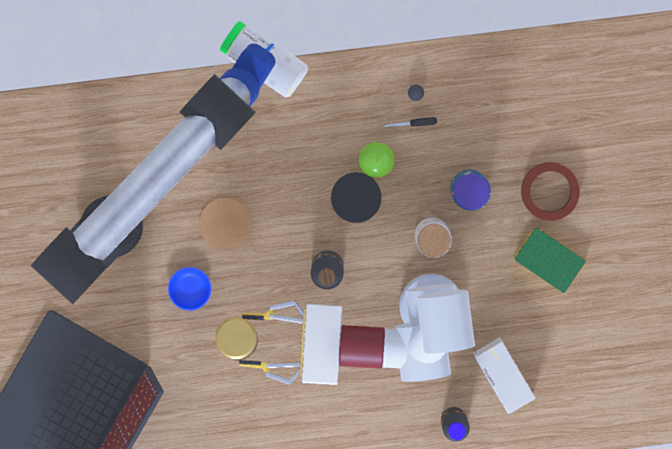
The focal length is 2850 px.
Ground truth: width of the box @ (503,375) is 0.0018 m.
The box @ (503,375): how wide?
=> 0.0018 m can't be right. It looks like about 0.06 m.
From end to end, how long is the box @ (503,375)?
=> 0.13 m.
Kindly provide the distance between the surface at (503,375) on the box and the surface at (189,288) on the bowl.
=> 0.6 m.
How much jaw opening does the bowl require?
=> 0.08 m.
